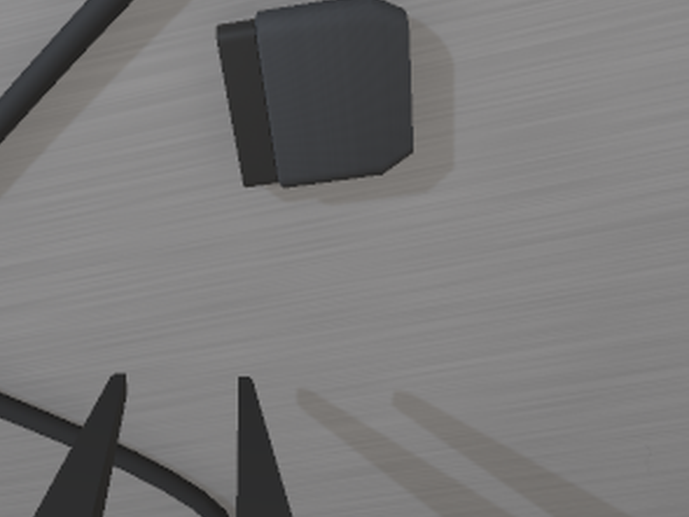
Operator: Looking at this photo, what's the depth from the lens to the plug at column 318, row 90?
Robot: 4.8 inches.
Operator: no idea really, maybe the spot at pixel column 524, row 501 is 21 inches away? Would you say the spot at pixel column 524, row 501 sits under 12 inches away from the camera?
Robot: Yep.
